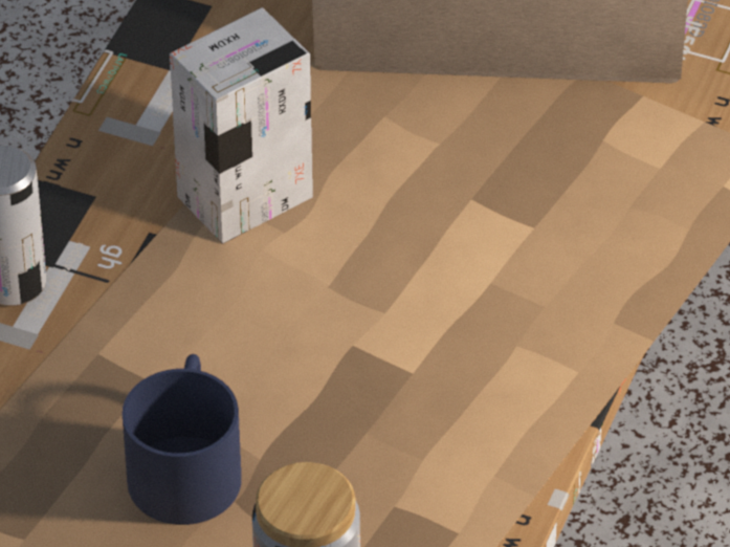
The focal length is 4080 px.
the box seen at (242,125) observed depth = 3.18m
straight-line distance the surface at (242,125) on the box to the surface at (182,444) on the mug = 0.26m
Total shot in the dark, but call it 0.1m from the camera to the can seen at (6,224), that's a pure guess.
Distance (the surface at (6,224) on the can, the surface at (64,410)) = 0.15m
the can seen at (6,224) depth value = 3.15m
